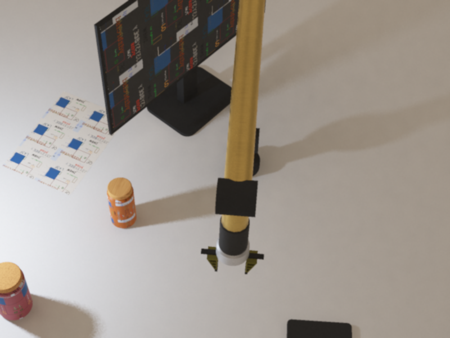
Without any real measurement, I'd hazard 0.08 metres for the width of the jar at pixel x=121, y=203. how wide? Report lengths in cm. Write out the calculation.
Depth ≈ 209.8 cm
Opposite edges: (108, 204), (134, 201)
Size in pixels = √((134 - 108)² + (204 - 201)²) = 26 px
Focal length ≈ 870 px
True size = depth × size in pixels / focal length = 209.8 × 26 / 870 = 6.3 cm
